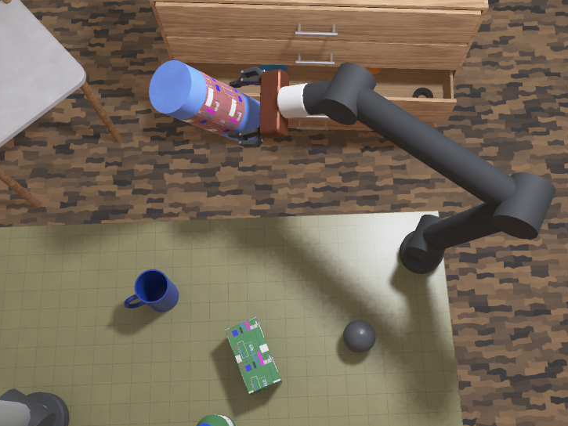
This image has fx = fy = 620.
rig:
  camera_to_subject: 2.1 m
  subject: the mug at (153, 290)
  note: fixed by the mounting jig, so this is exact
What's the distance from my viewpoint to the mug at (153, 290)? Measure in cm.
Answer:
210cm
